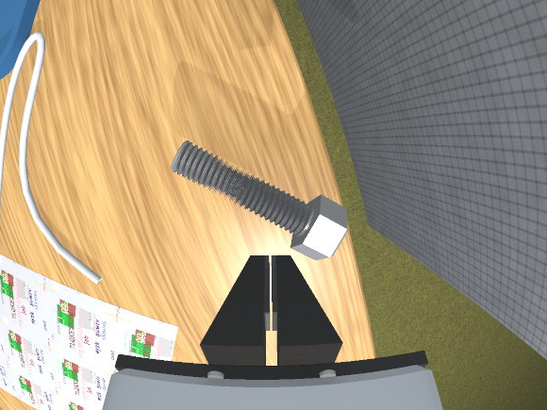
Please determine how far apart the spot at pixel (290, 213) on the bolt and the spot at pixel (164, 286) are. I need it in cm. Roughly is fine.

About 10 cm

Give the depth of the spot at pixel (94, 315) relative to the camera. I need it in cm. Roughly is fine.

About 18 cm

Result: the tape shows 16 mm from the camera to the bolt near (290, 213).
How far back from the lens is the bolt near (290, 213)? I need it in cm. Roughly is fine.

About 16 cm, going by the photo. Is 16 mm a typo?

